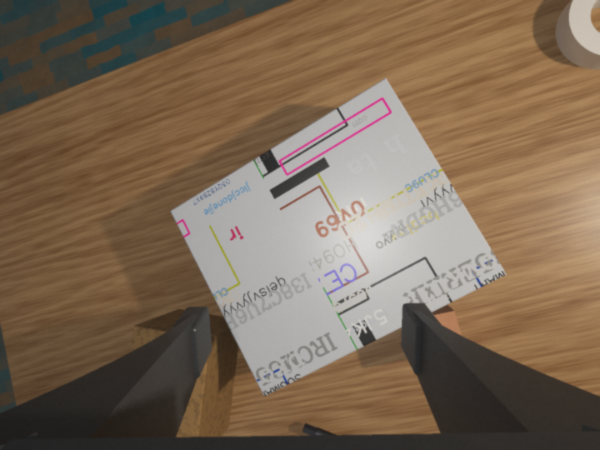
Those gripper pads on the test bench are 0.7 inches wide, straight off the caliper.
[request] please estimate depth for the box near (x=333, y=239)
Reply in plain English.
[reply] Its depth is about 9.2 inches.
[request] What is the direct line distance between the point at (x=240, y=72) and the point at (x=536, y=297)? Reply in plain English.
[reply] It comes to 11.3 inches.
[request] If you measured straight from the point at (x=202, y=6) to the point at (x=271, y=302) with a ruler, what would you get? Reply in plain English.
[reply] Around 55.9 inches, point to point.
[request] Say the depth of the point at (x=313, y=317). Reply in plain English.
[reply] It's about 9.2 inches away.
